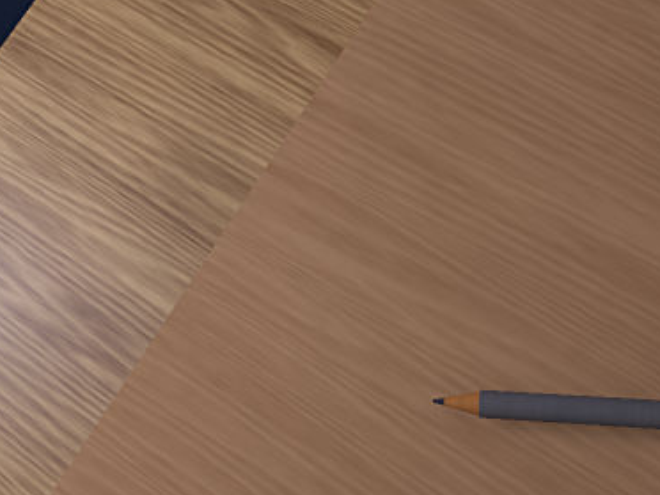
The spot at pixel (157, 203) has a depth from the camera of 8.6 inches.
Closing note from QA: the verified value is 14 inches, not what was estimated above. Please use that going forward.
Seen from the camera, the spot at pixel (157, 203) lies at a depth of 14 inches.
